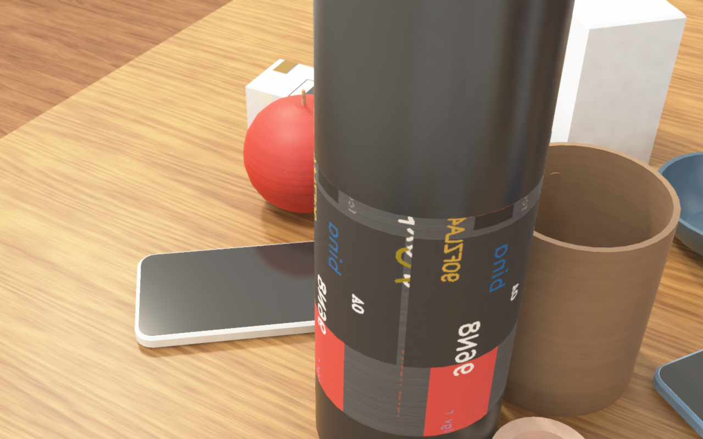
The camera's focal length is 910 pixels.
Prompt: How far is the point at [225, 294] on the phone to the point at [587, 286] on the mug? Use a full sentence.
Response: Going straight from the point at [225, 294] on the phone to the point at [587, 286] on the mug covers 201 mm.

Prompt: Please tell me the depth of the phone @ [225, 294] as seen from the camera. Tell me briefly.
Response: The phone @ [225, 294] is at a depth of 496 mm.

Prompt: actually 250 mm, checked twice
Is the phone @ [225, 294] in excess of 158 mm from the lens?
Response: Yes

